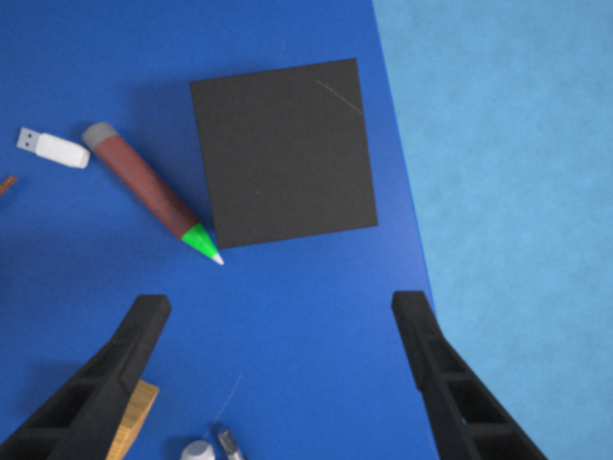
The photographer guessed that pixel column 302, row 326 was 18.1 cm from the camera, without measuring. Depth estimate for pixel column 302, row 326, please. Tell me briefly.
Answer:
Estimated at 20.5 cm.
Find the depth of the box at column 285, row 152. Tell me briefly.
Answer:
It's about 14.3 cm away.
